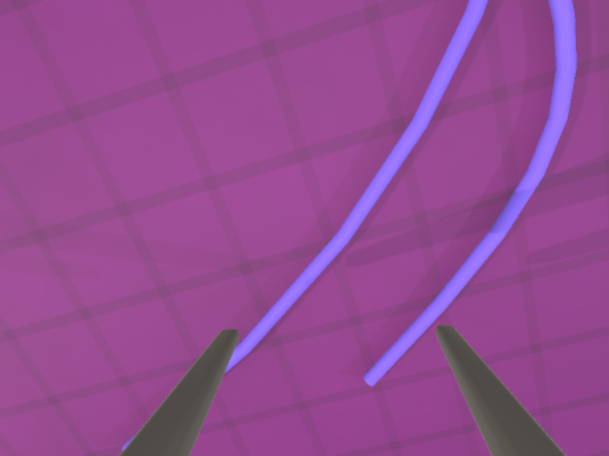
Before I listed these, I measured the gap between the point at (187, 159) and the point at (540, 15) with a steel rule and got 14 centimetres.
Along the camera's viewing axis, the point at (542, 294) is 14 centimetres out.
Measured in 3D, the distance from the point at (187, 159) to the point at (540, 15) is 14 centimetres.
